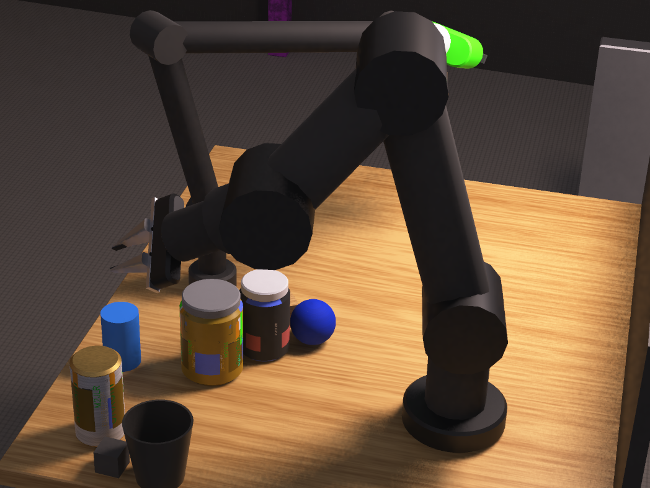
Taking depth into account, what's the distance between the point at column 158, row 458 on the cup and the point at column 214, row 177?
0.49 meters

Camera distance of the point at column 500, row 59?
4.75 meters

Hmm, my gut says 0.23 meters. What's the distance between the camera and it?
4.75 meters

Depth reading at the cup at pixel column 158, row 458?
1.7 meters

